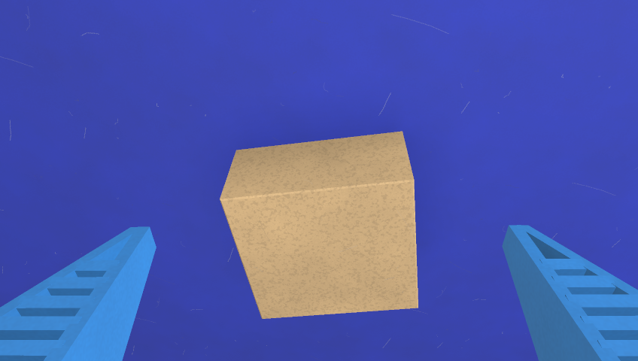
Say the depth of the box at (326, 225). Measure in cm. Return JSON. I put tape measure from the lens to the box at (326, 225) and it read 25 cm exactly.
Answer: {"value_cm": 25}
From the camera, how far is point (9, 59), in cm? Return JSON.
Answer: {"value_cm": 25.3}
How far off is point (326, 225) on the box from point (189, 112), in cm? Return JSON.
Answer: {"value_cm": 10.6}
